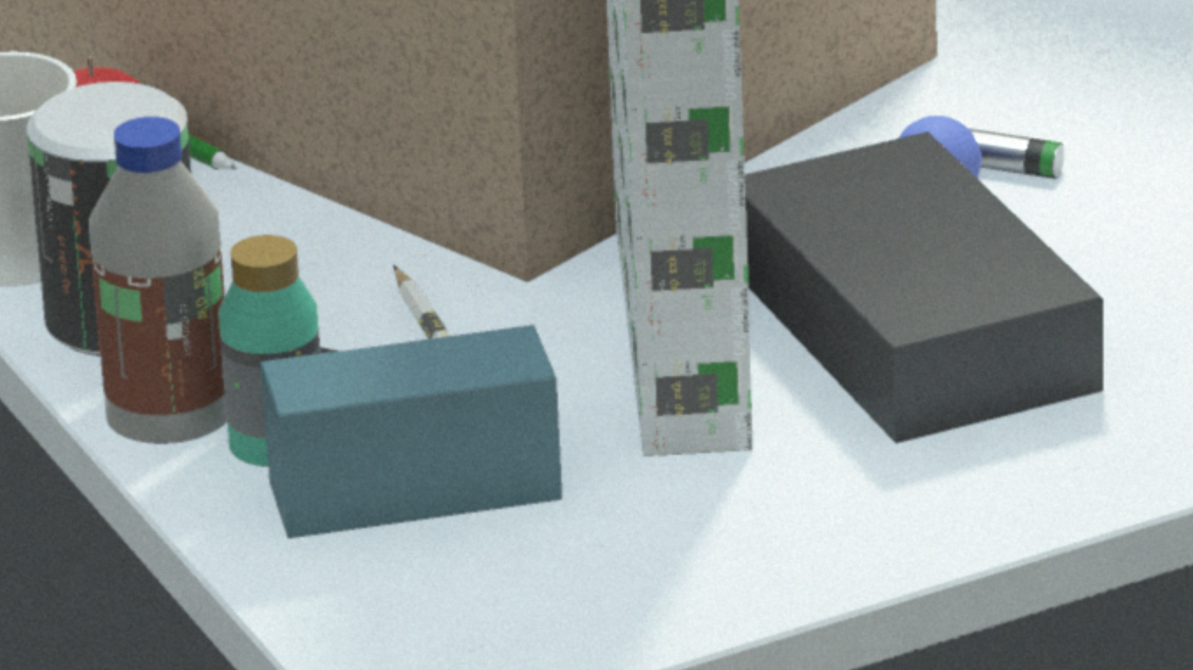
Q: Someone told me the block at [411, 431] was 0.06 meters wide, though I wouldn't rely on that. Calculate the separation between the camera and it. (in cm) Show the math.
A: Actual size ≈ 7.8 cm
Edges: (401, 344), (425, 519)
Size in the image = sqrt((425 - 401)^2 + (519 - 344)^2) = 177 px
Focal length ≈ 6380 px
Distance from the camera = focal length * actual size / size in the image = 6380 * 7.8 / 177 = 281.2 cm
